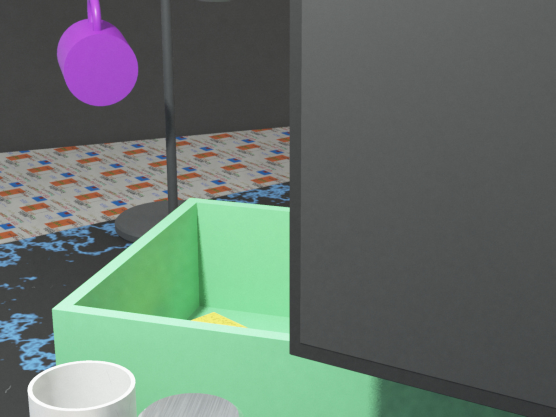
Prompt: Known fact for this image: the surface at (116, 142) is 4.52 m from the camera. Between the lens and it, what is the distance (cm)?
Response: 452

